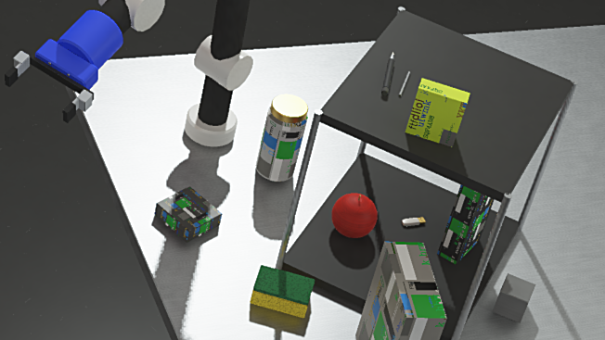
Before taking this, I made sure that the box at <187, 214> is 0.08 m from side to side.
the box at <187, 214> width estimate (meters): 0.08
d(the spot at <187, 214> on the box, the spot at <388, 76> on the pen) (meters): 0.37
